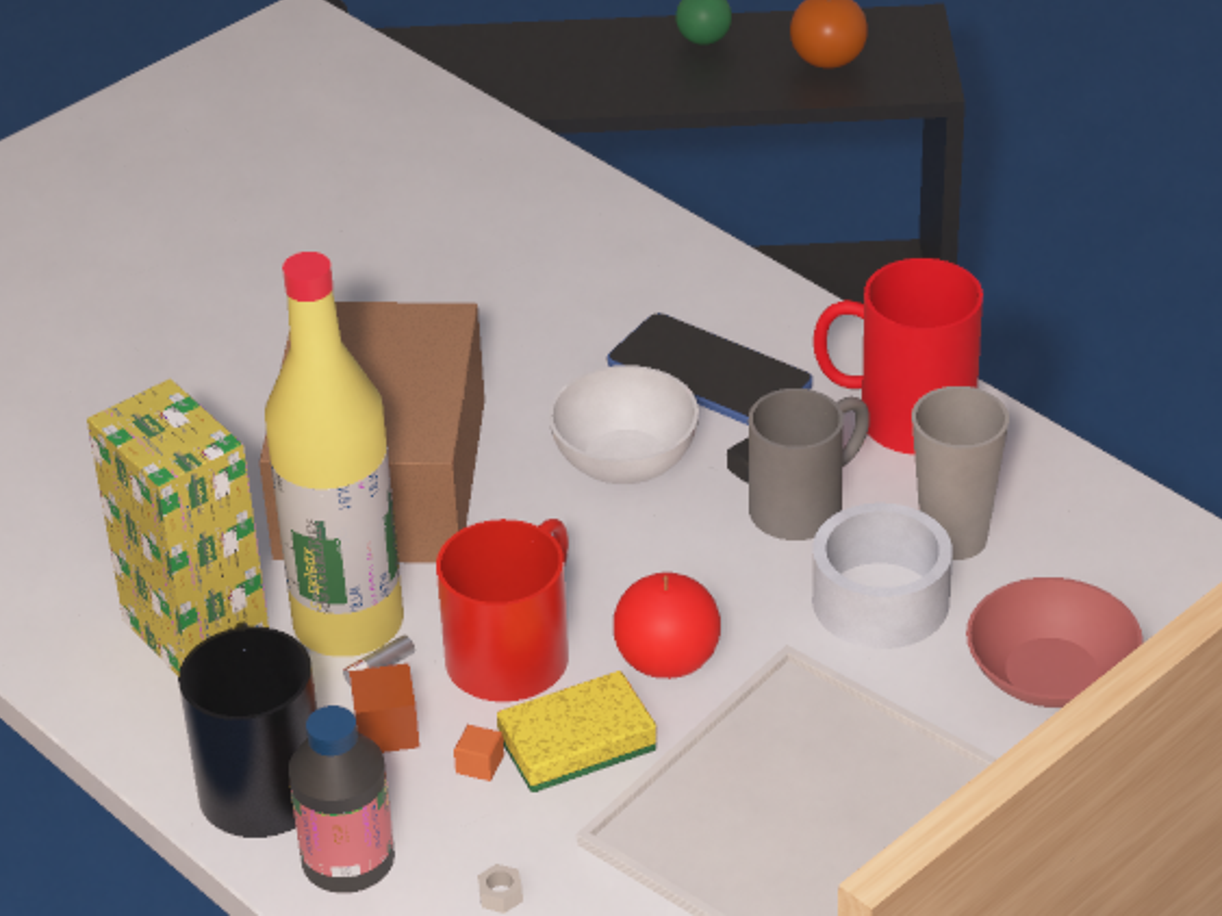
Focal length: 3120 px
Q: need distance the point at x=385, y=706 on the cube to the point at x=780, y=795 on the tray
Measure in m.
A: around 0.26 meters
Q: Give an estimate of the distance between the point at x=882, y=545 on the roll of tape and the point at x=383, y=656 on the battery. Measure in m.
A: around 0.35 meters
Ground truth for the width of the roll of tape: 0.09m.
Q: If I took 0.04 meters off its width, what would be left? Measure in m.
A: 0.05 meters
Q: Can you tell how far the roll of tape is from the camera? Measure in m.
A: around 2.12 meters
